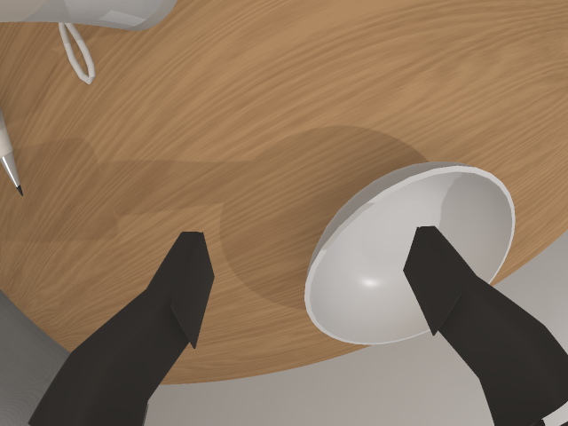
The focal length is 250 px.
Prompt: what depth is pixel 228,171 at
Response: 6 inches

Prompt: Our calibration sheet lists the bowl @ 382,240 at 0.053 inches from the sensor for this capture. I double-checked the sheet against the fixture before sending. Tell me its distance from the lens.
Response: I think there's been a mix-up: it looks like 7 inches, not 0.053 inches.

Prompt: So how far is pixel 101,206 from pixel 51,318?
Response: 13 inches

